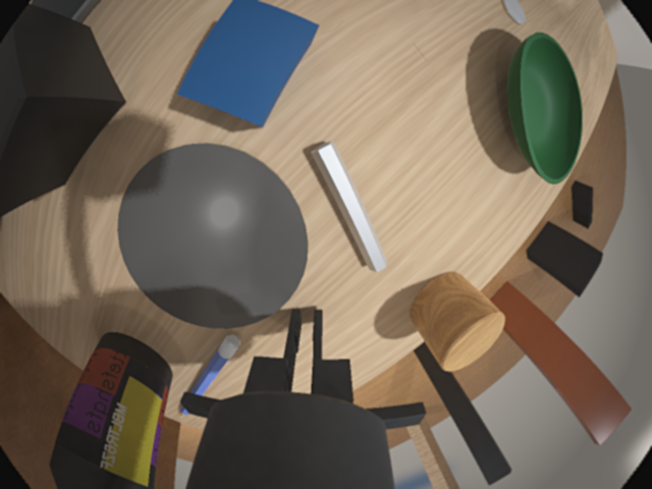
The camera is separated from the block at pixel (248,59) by 5.2 centimetres.
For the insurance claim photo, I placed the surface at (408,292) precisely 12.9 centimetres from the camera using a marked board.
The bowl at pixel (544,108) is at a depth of 8.8 centimetres.
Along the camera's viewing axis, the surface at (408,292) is 12.9 centimetres out.
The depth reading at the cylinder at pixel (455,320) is 10.1 centimetres.
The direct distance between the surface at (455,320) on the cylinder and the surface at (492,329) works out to 2.7 centimetres.
